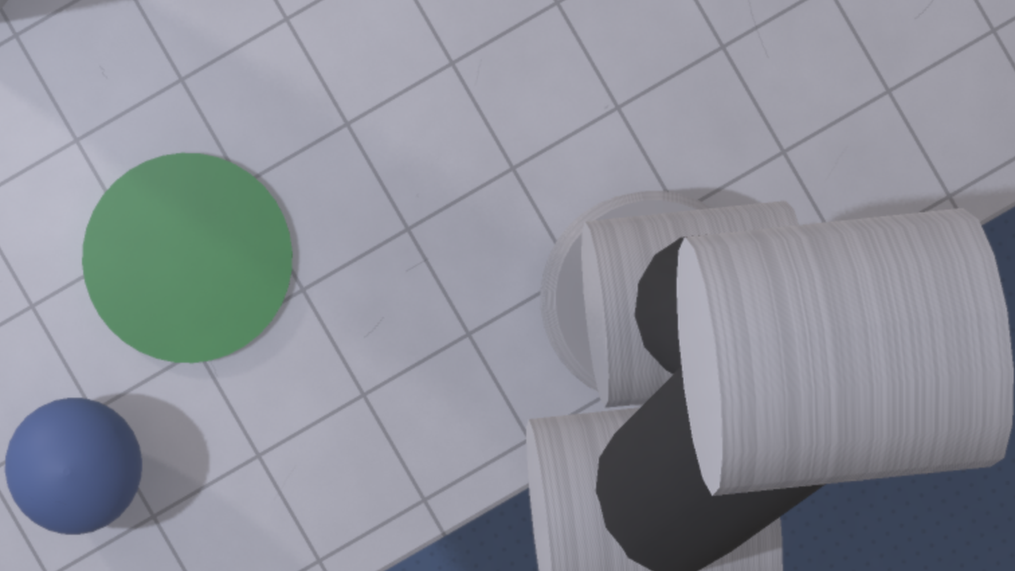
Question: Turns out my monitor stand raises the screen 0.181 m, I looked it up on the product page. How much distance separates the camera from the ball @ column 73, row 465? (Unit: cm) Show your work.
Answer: Physical span ≈ 5.5 cm
Edges: (6, 466), (141, 466)
Apparent span = 141 - 6 = 135 px
Focal length ≈ 2550 px
Distance from the camera = focal length · physical span / apparent span = 2550 · 5.5 / 135 = 103.9 cm
